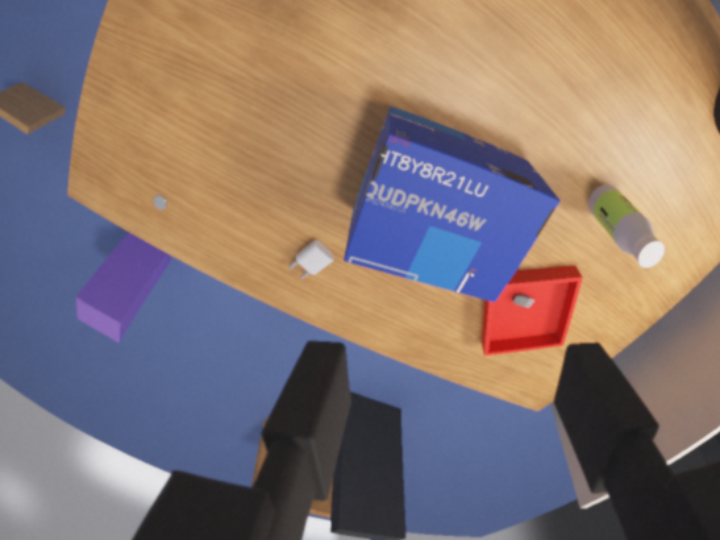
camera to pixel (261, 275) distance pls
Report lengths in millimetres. Pixel (261, 275) sits about 457 mm away.
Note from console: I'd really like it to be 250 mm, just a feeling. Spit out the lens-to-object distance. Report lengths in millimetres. Depth: 457 mm.
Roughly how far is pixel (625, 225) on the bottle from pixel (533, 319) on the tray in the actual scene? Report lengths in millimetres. It comes to 210 mm.
